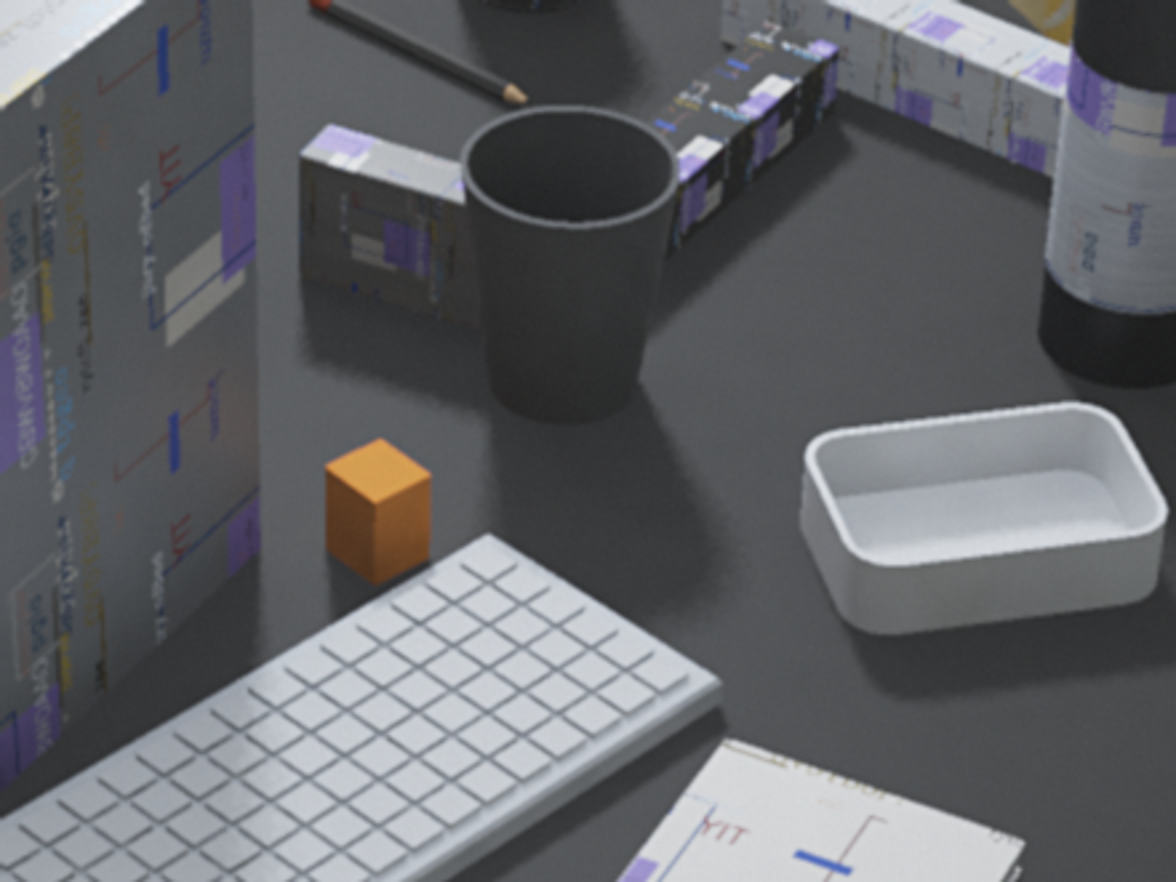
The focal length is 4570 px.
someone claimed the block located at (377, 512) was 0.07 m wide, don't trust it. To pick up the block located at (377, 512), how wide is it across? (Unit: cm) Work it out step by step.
Distance from the camera ~ 183.5 cm
Endpoints: (326, 512), (428, 512)
Apparent span = 428 - 326 = 102 px
Real span = distance from the camera * apparent span / focal length = 183.5 * 102 / 4570 = 4.1 cm
